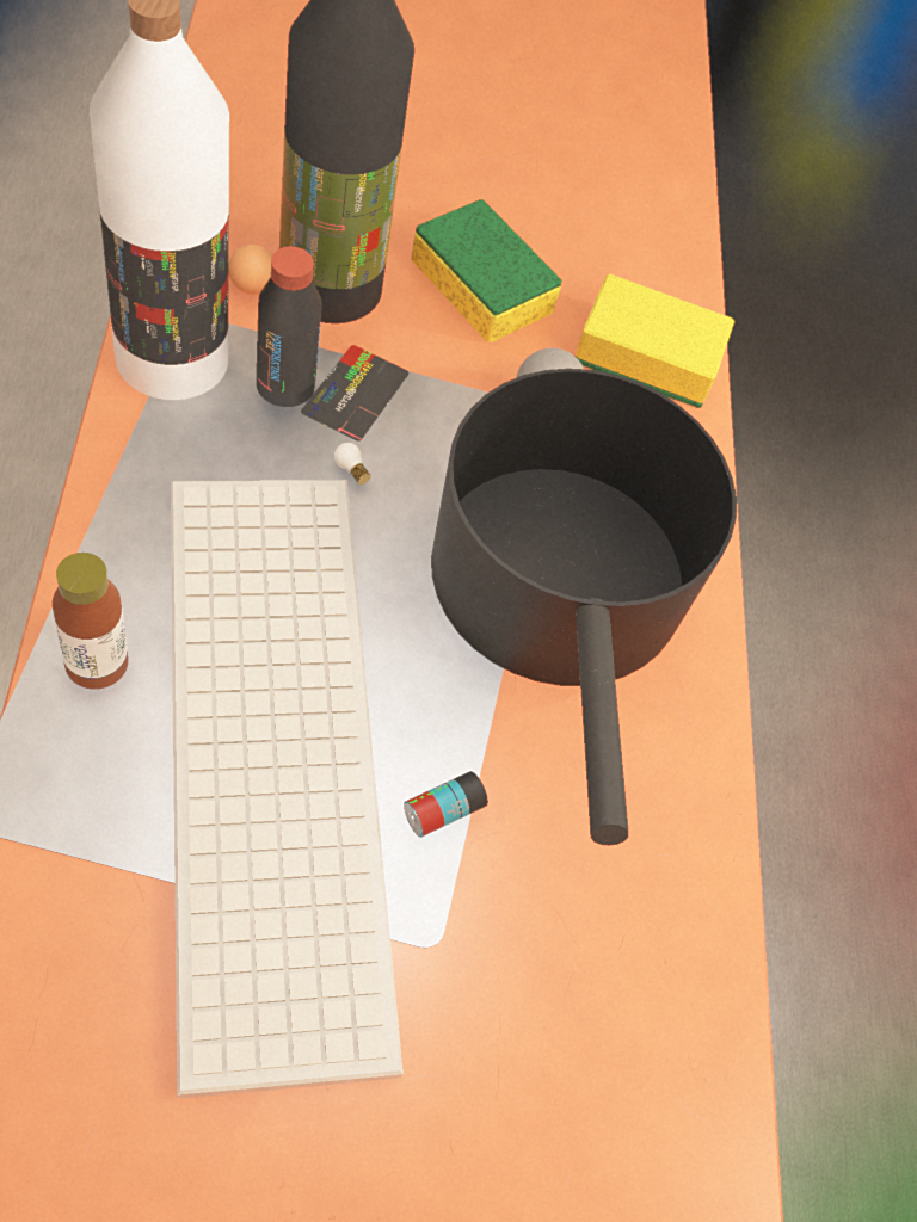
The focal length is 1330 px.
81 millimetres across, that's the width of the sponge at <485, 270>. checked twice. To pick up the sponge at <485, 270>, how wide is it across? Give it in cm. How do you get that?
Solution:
Physical size ≈ 8.1 cm, as given
So the width is 8.1 cm.
